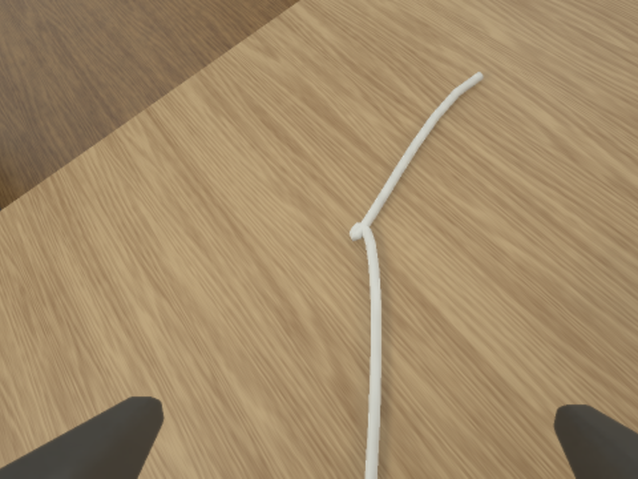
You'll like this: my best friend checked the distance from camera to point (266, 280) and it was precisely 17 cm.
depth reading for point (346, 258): 16.5 cm
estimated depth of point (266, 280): 17 cm
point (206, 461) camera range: 14.7 cm
